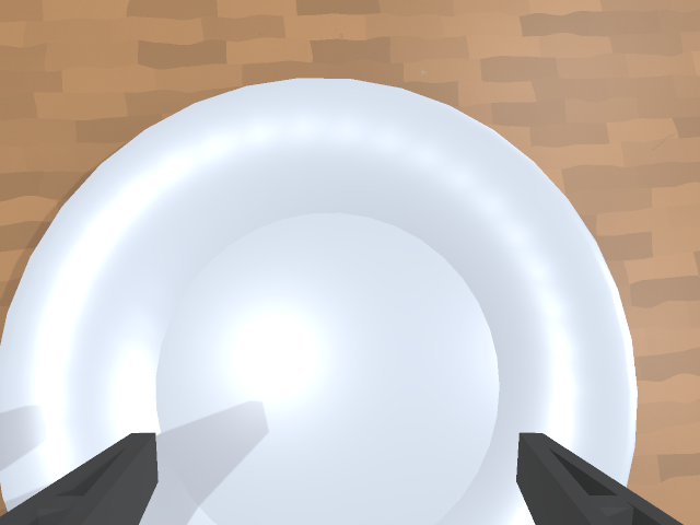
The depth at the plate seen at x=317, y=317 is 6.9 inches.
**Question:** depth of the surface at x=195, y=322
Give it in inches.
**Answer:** 6.7 inches

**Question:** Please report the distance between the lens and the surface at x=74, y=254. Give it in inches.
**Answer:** 6.3 inches

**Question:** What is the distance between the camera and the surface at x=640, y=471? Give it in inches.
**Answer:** 7.3 inches

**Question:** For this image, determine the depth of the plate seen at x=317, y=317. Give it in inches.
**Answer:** 6.9 inches

